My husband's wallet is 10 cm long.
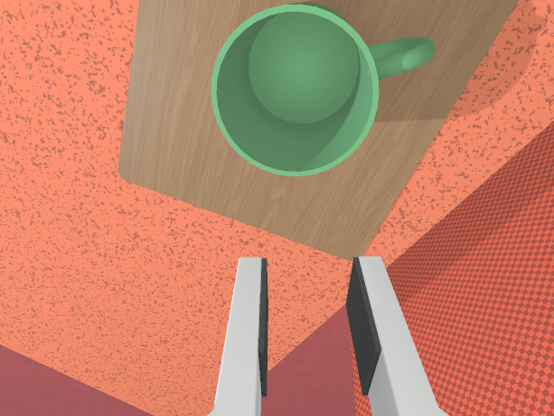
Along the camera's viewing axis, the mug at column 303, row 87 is 27.6 cm out.
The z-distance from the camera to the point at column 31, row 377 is 165.1 cm.
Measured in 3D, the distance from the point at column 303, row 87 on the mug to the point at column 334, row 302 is 22.9 cm.
